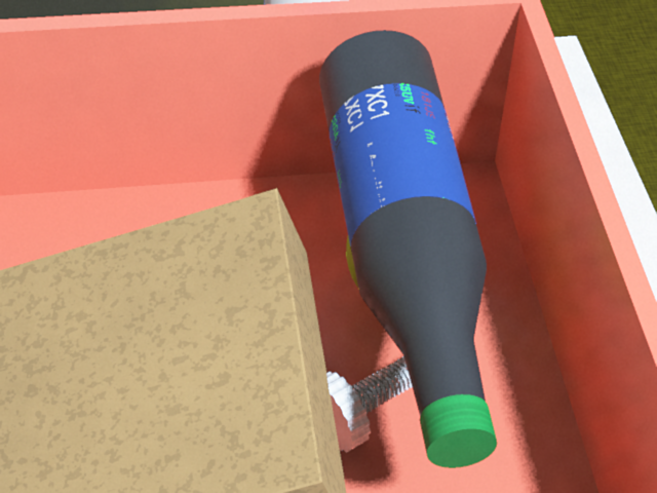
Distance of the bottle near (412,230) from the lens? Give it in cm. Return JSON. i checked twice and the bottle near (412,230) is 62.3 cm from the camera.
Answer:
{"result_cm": 62.3}
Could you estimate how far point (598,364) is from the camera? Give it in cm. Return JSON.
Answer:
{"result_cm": 66.4}
